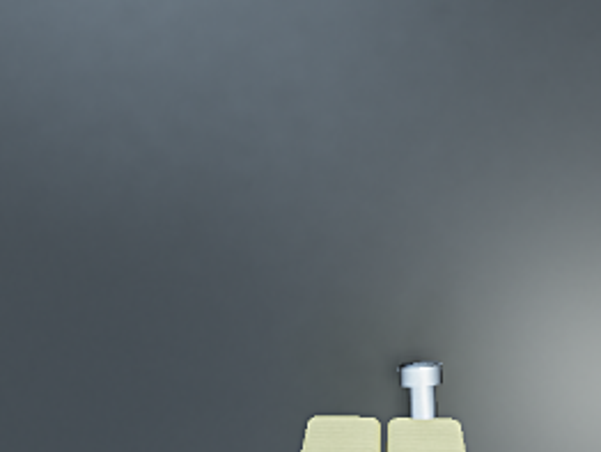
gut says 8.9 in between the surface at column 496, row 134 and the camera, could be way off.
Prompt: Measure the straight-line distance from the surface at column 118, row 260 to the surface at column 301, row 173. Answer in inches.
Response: Around 3 in

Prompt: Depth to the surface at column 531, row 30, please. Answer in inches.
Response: Around 10.9 in

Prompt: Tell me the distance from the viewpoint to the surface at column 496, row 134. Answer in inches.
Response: Around 10.8 in

